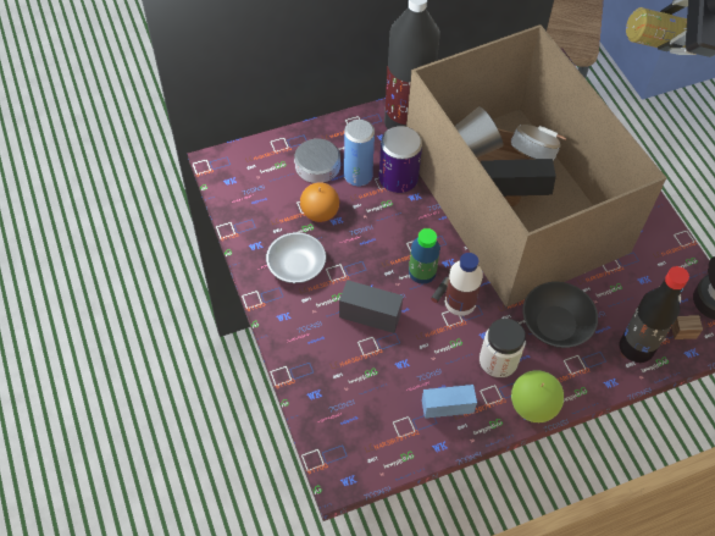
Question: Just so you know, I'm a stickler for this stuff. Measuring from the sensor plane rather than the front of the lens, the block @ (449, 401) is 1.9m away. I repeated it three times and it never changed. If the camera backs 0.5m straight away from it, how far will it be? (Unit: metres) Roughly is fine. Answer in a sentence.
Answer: That would be 2.4m.

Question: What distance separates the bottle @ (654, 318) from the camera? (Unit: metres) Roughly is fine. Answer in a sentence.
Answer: That's 1.9m.

